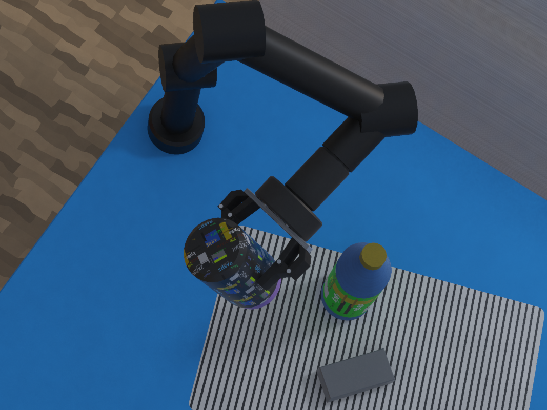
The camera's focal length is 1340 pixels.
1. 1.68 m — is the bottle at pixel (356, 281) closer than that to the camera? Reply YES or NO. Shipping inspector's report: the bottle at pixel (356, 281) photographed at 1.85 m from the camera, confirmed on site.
NO.
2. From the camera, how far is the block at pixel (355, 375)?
1.94 m.
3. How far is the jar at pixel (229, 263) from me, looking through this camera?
1.55 m.
